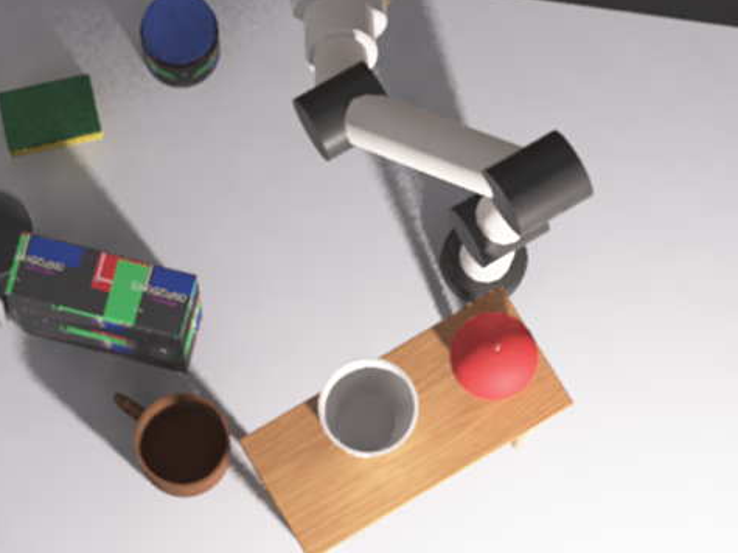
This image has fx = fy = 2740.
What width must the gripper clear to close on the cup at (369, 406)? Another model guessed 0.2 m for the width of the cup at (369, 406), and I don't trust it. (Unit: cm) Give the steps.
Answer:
Depth ≈ 233.4 cm
Endpoints: (319, 406), (417, 406)
Apparent size = 417 − 319 = 98 px
Real size = depth × apparent size ÷ focal length = 233.4 × 98 ÷ 2740 = 8.3 cm
